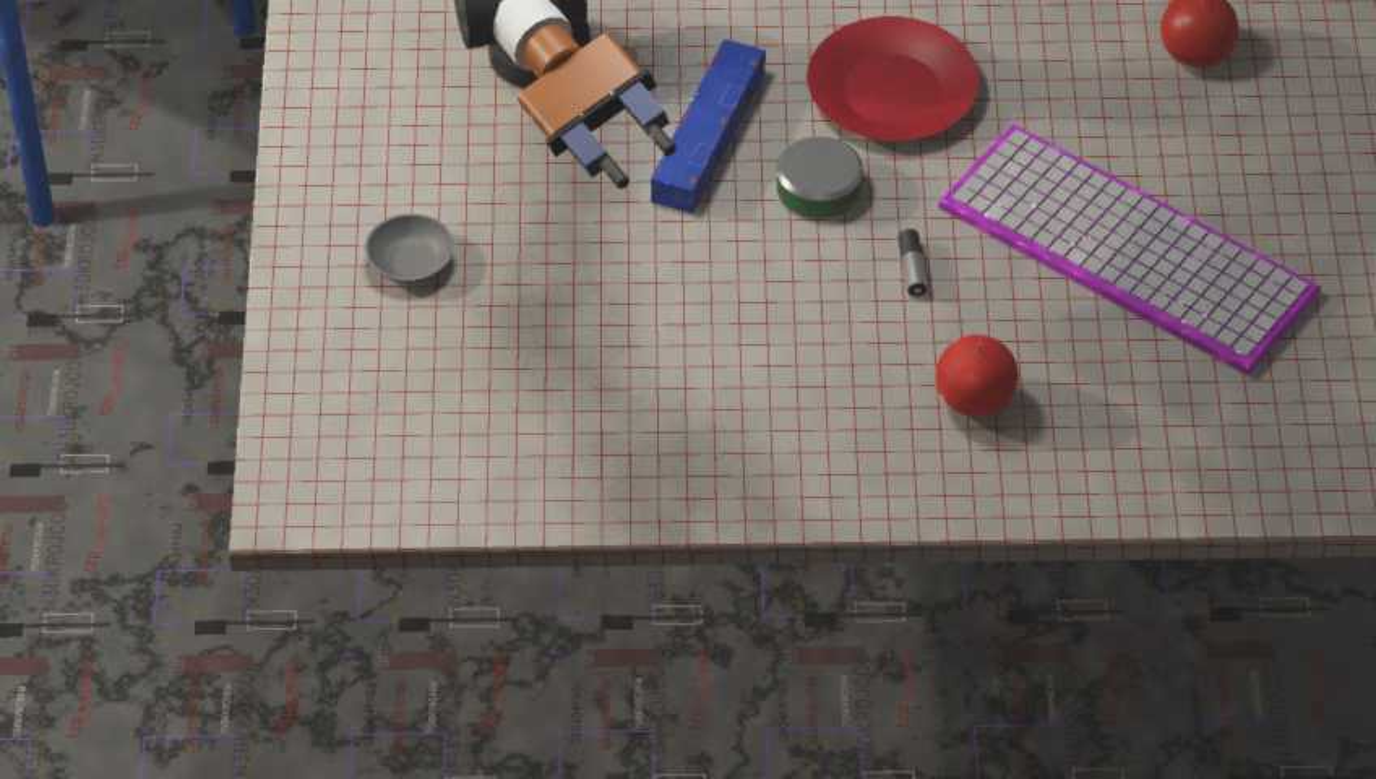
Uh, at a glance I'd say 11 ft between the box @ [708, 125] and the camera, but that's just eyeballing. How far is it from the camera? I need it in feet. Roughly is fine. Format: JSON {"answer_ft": 13}
